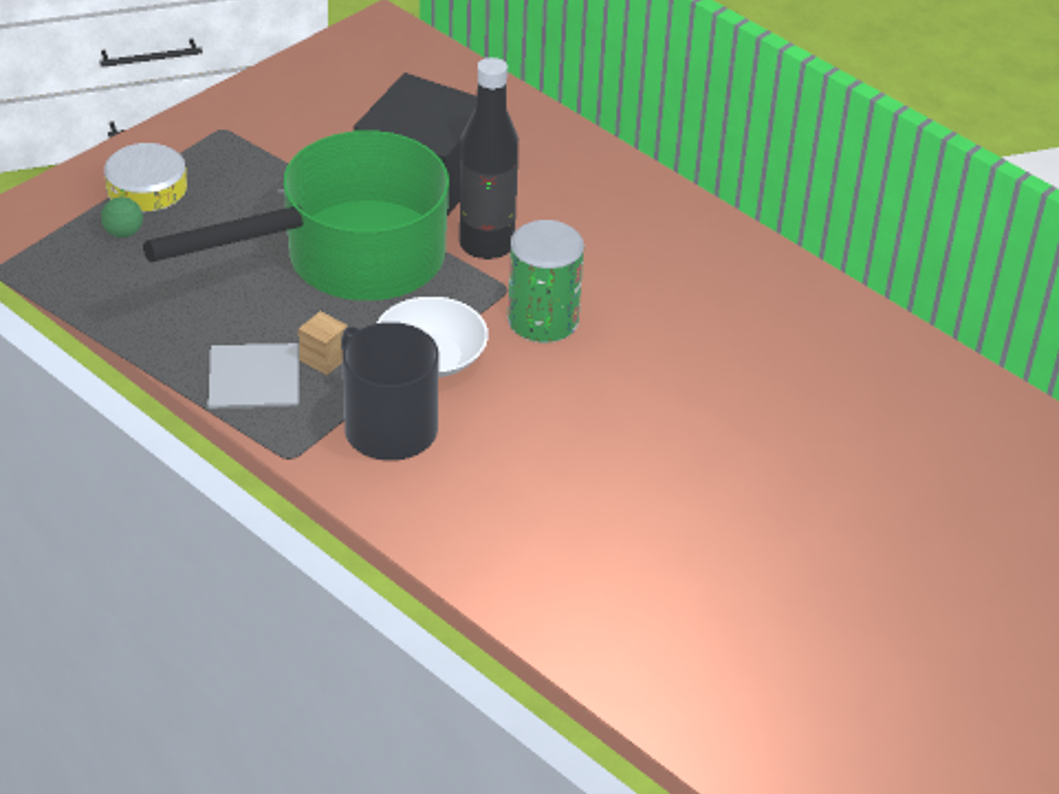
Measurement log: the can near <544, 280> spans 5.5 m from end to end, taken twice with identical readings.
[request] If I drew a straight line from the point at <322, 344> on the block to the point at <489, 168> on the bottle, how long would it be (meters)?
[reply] About 0.26 m
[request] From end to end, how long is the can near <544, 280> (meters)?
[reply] About 0.12 m, going by the photo. Is 5.5 m a typo?
